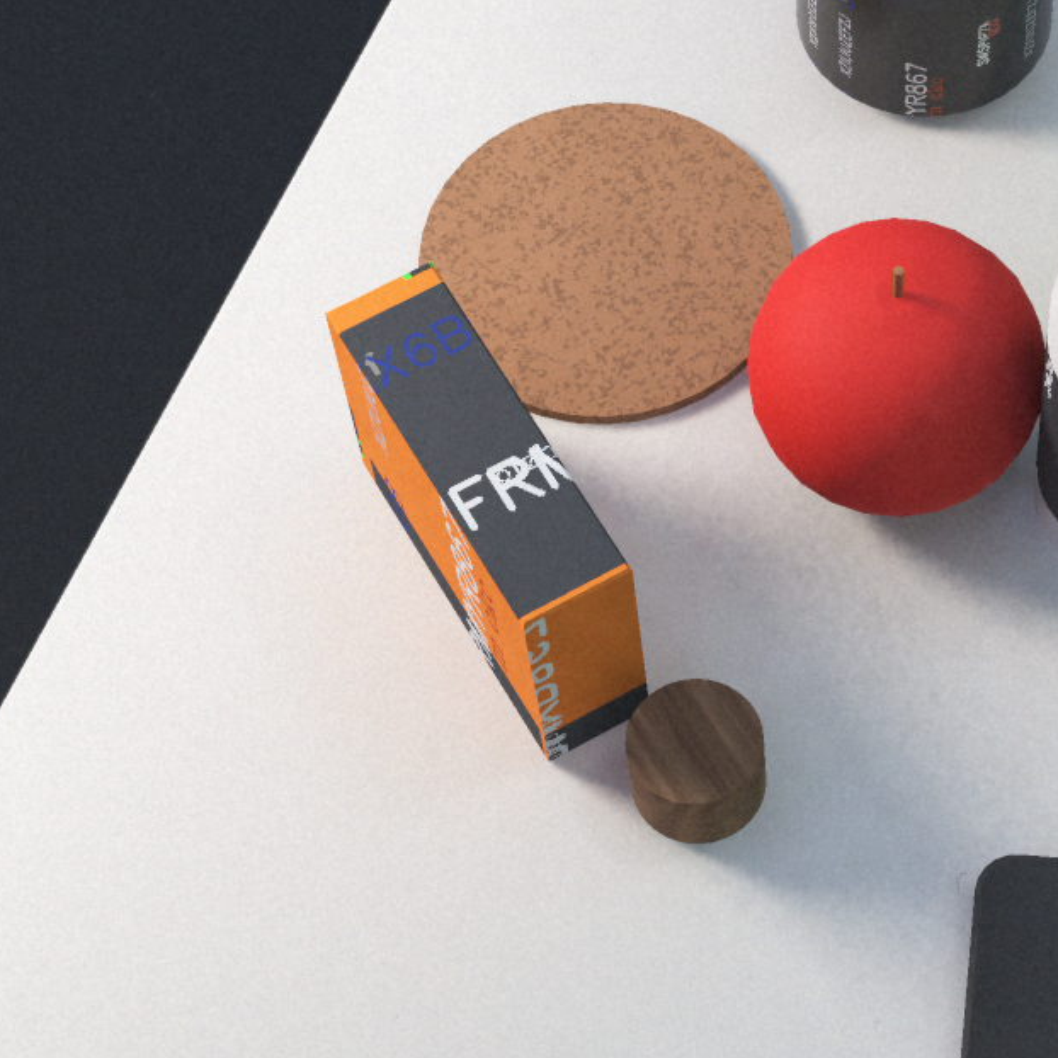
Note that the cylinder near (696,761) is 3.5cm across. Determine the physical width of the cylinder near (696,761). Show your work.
Actual span = 3.5 cm (from the question)
There's nothing to calculate: the width is 3.5 cm.
